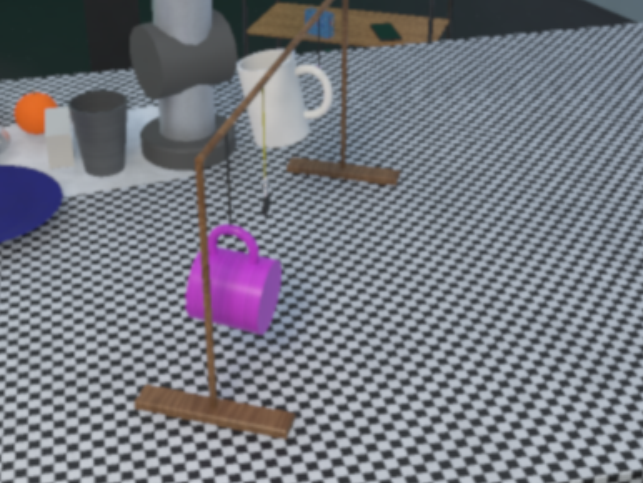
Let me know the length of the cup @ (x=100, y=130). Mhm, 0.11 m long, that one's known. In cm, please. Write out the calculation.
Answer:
True size ≈ 11.0 cm (from the question)
So the length is 11.0 cm.
